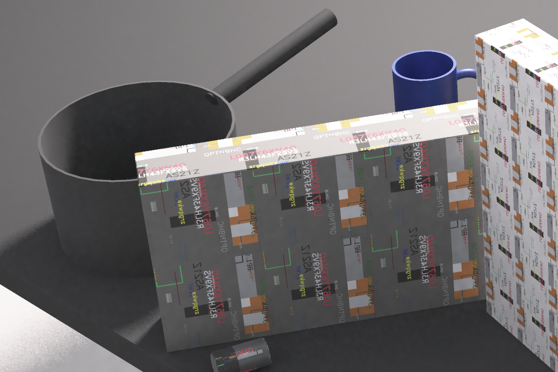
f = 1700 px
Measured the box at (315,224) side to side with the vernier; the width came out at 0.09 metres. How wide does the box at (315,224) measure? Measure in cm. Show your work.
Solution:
Real size = 9.0 cm (your figure)
There's nothing to calculate: the width is 9.0 cm.
